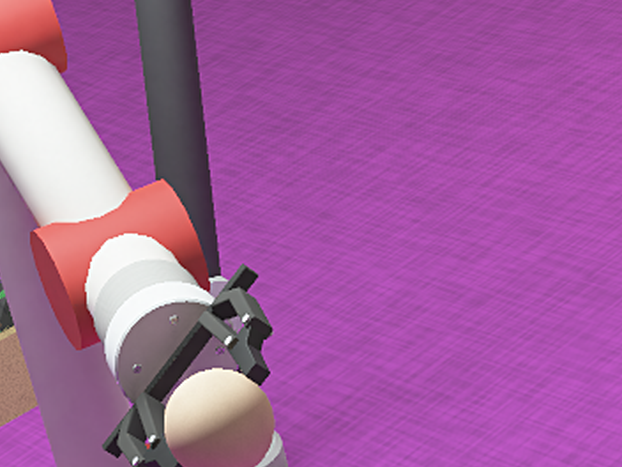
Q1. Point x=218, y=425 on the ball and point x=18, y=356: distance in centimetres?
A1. 81.3 centimetres.

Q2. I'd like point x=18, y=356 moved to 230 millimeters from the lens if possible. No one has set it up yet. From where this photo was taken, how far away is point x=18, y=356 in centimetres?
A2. 195 centimetres.

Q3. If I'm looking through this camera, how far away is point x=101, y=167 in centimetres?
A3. 137.9 centimetres.

